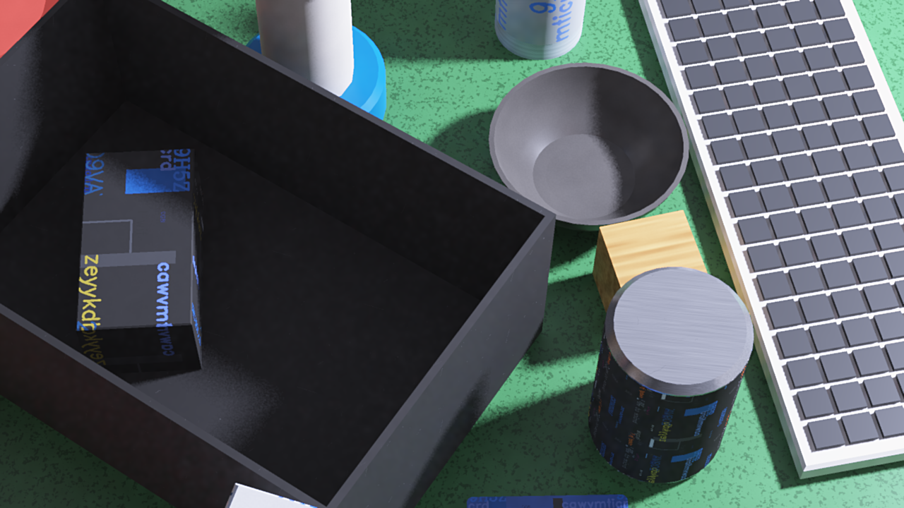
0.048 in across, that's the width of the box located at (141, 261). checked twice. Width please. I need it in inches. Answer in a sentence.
I think there's been a mix-up: it looks like 2.6 in, not 0.048 in.
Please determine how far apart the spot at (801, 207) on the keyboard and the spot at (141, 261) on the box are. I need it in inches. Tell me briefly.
~15 in
